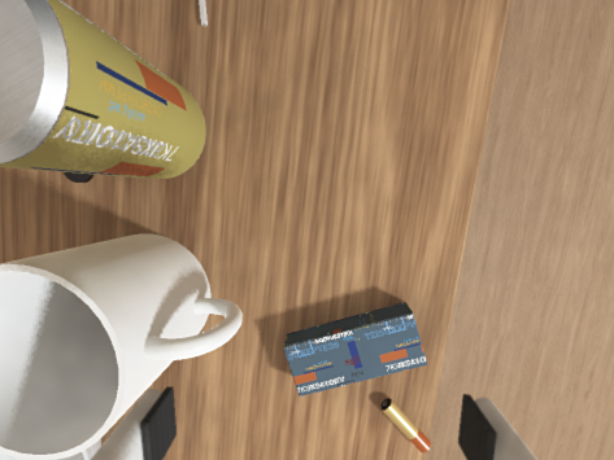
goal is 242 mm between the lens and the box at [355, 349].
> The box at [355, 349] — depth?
208 mm from the camera.
